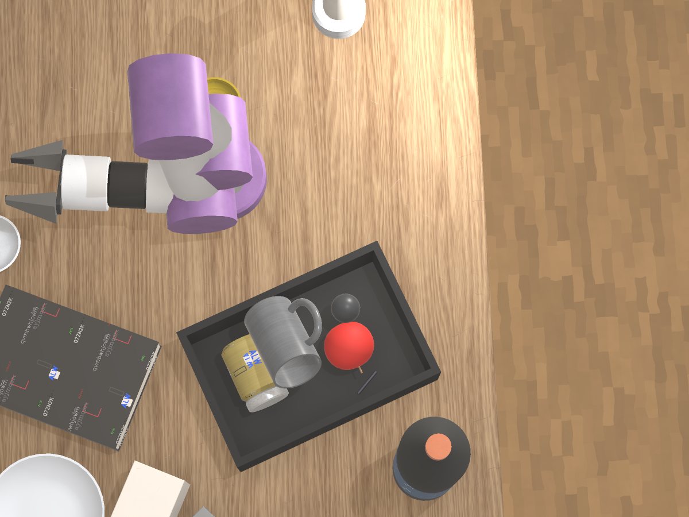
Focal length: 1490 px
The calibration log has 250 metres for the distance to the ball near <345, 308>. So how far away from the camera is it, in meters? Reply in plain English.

About 2.02 metres, going by the photo. Is 250 metres a typo?

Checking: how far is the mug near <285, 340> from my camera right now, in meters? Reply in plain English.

It's 1.95 metres away.

